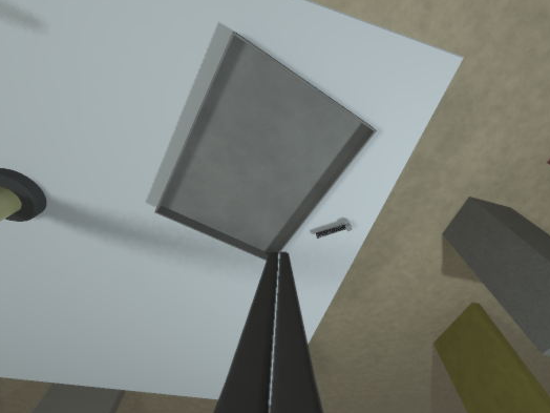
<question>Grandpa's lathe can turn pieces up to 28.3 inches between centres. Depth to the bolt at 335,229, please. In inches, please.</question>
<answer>17.3 inches</answer>
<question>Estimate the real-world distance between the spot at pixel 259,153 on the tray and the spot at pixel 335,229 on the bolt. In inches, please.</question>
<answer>7.4 inches</answer>
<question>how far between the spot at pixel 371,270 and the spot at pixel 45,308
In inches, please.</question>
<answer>68.1 inches</answer>
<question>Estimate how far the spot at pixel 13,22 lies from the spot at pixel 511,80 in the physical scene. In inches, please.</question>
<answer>67 inches</answer>
